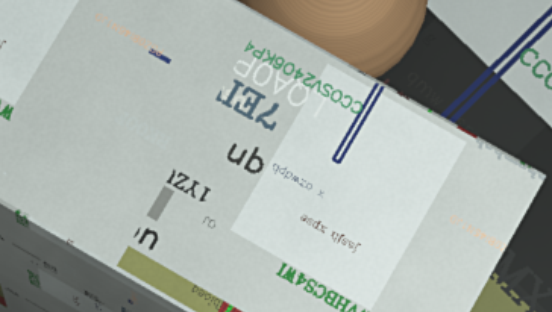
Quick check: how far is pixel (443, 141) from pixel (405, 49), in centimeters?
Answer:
20 centimeters or so.
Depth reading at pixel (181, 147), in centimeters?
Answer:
Approximately 59 centimeters.
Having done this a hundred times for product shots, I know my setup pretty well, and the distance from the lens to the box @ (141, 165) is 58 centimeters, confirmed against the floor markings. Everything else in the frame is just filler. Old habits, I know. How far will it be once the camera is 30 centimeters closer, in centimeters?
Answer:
Going by the figure you gave, it's 28 centimeters.
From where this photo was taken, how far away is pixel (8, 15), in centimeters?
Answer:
The depth is 58 centimeters.
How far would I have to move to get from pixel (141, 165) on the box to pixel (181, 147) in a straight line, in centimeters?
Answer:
I get 1 centimeter.
